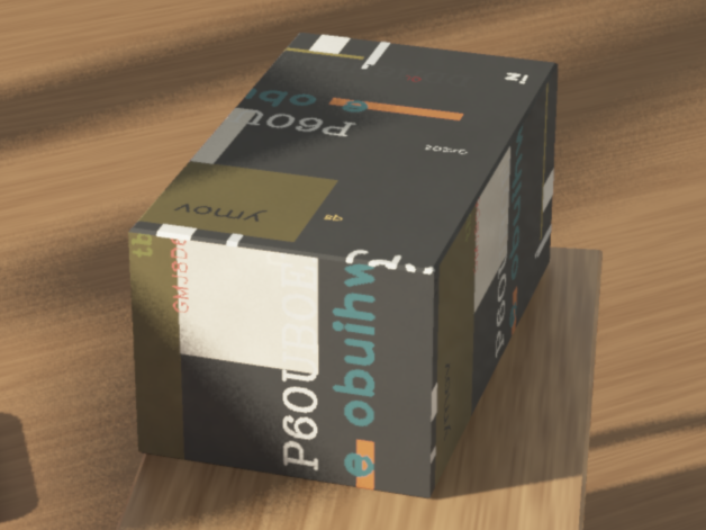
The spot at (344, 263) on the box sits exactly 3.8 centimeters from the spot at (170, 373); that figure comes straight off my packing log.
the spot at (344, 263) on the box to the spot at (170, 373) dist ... 3.8 centimeters
